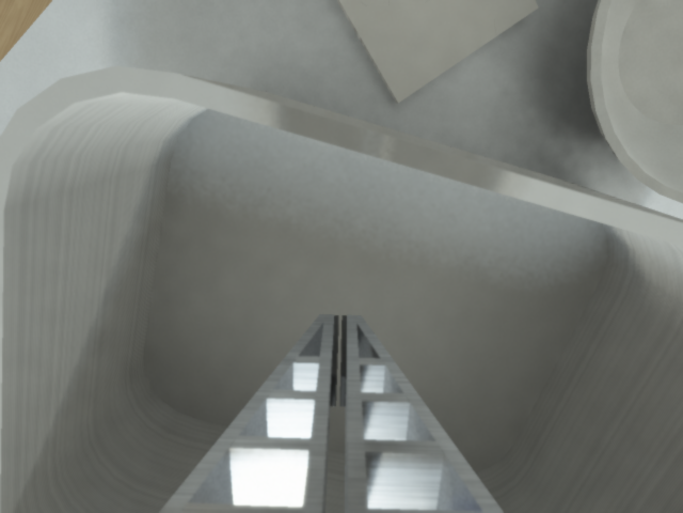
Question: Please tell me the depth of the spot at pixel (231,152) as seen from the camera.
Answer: about 16.3 cm

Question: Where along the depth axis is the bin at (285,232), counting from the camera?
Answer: about 17.4 cm

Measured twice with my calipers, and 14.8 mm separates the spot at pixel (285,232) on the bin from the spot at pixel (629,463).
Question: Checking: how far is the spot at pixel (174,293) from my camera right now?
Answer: about 18.4 cm

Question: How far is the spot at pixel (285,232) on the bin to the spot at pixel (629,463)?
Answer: That 14.8 mm doesn't fit this picture. I'd estimate 14.8 cm.

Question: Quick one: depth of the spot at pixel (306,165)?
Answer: about 16.4 cm

